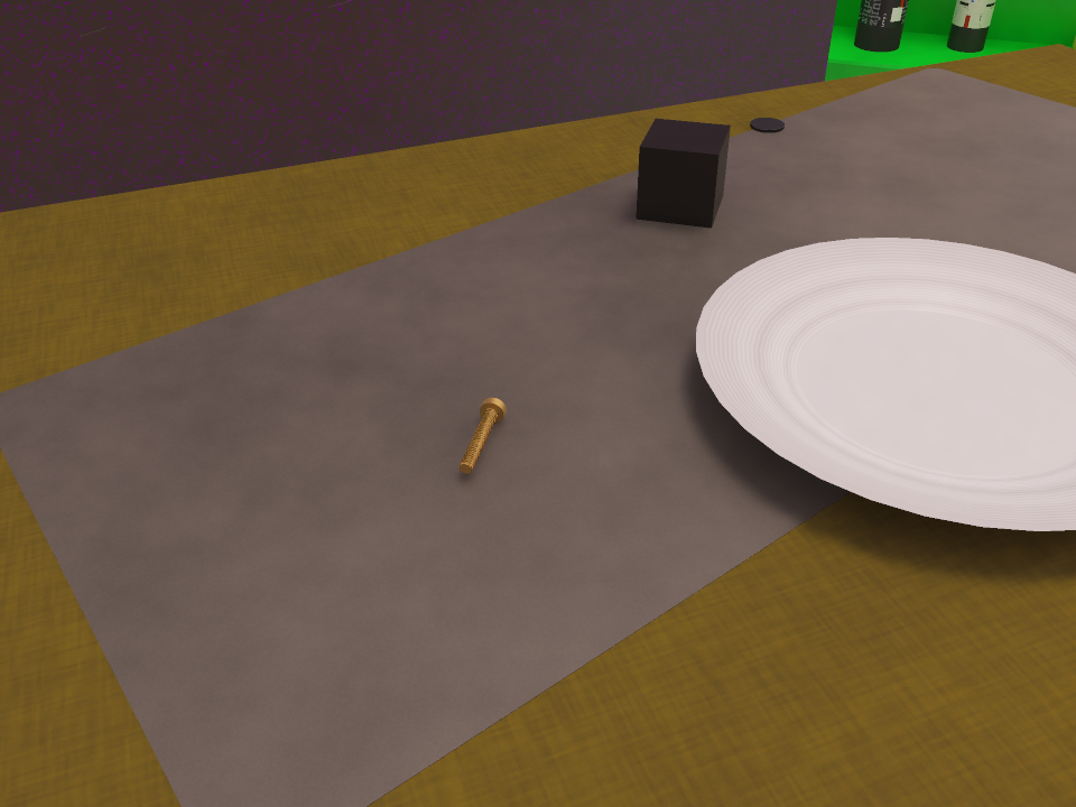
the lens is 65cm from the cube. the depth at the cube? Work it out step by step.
Distance from the camera ~ 65.0 cm (as stated)
So the depth is 65.0 cm.
